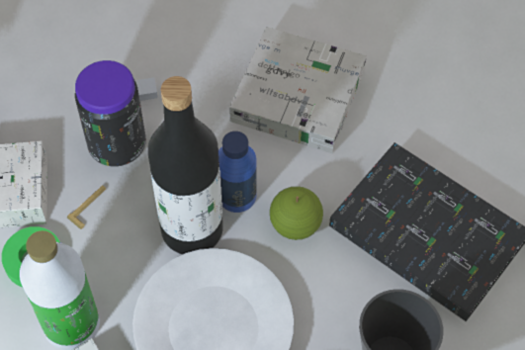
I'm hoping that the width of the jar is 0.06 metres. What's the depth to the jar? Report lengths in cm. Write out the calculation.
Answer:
True size ≈ 7.3 cm
Edges: (81, 120), (140, 105)
Size in the image = √((140 - 81)² + (120 - 105)²) = 61 px
Focal length ≈ 1080 px
Distance from the camera = focal length · true size / size in the image = 1080 · 7.3 / 61 = 129.2 cm
